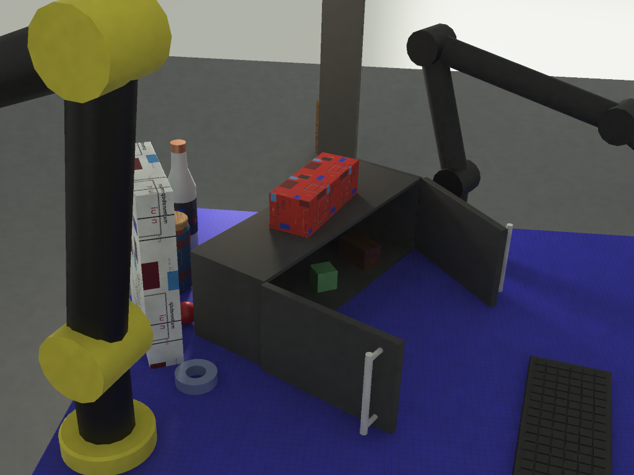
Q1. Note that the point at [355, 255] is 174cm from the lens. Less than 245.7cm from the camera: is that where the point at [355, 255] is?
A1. Yes.

